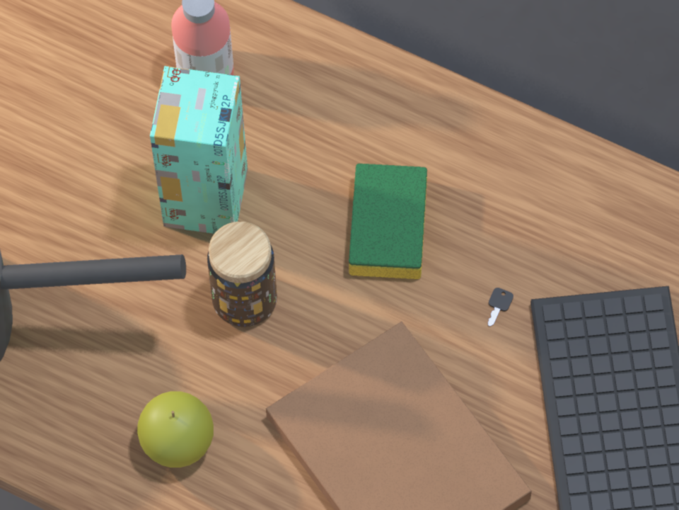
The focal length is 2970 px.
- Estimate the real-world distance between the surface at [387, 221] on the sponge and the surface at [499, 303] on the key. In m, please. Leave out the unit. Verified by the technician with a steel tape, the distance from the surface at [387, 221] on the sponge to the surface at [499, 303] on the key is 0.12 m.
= 0.12
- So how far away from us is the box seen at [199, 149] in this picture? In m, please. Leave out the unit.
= 2.46
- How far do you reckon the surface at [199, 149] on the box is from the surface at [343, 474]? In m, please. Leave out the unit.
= 0.3
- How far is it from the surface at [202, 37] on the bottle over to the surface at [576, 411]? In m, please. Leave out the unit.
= 0.46
